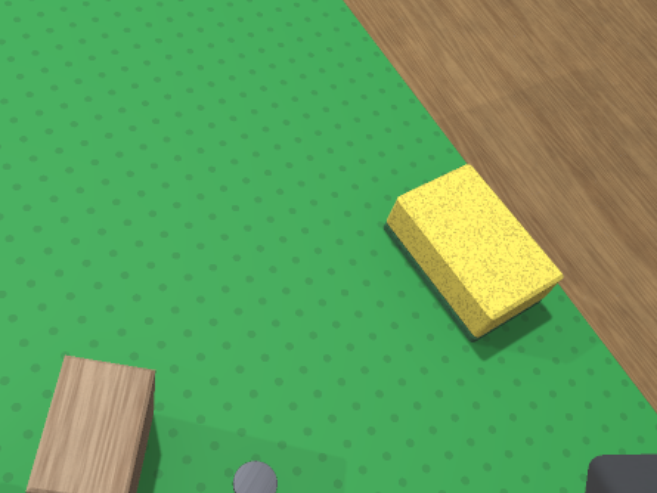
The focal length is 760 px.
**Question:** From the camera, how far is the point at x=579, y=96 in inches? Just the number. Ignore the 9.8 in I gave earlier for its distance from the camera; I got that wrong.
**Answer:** 62.8

